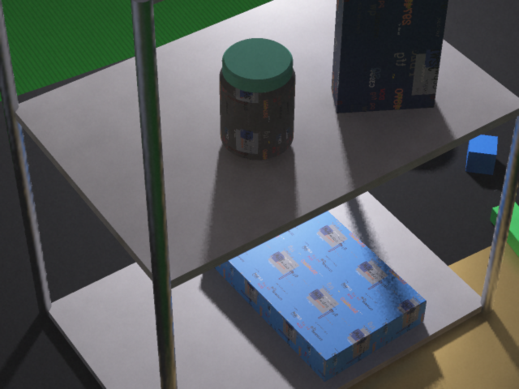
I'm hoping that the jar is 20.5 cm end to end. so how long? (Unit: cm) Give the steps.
Depth ≈ 114.9 cm
Opposite edges: (257, 38), (257, 160)
Apparent size = 160 - 38 = 122 px
Focal length ≈ 1280 px
Real size = depth · apparent size / focal length = 114.9 · 122 / 1280 = 11.0 cm
